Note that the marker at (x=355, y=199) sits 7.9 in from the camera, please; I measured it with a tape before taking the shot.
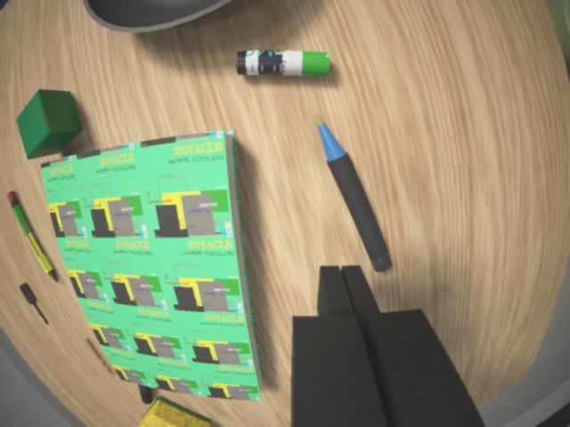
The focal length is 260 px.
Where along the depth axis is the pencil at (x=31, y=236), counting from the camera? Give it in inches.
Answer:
9.2 in from the camera.
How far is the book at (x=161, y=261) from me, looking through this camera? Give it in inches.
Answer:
The depth is 8 in.
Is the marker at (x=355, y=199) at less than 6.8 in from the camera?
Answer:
no
